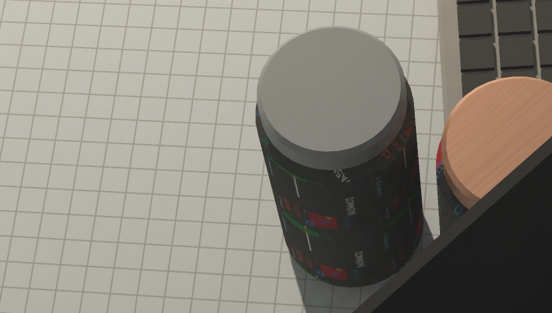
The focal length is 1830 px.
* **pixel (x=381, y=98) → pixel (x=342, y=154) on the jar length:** 3 centimetres
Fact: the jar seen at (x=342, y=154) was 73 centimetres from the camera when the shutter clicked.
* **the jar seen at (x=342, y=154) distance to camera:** 73 centimetres
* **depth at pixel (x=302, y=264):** 85 centimetres
